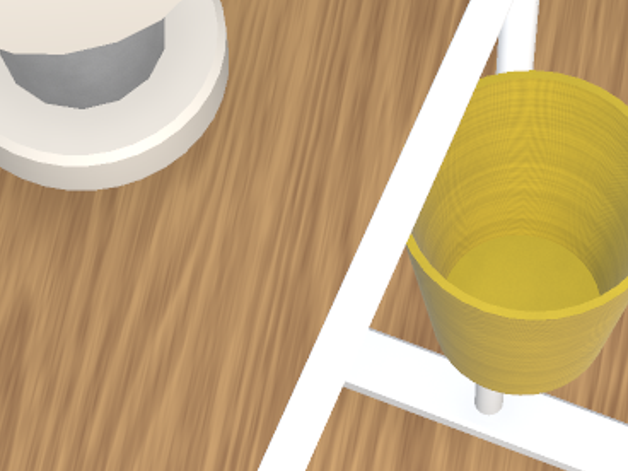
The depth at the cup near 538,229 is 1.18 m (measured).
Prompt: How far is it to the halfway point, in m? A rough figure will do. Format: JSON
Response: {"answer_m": 0.59}

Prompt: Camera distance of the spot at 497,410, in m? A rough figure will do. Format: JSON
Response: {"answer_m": 1.54}

